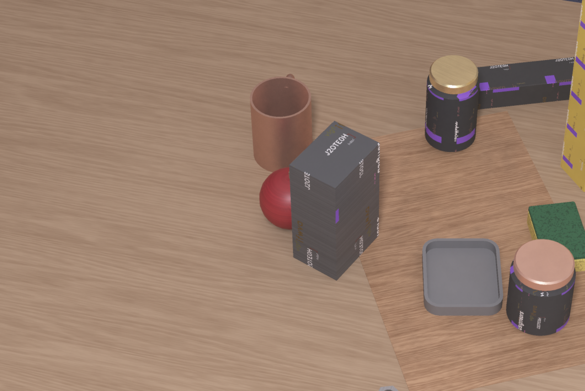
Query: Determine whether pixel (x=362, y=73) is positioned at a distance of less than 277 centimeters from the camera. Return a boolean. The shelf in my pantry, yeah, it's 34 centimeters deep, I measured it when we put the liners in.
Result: True
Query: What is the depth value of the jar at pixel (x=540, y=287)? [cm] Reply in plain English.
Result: It's roughly 182 centimeters from the lens.
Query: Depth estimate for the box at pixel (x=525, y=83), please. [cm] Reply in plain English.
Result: About 214 centimeters from the camera.
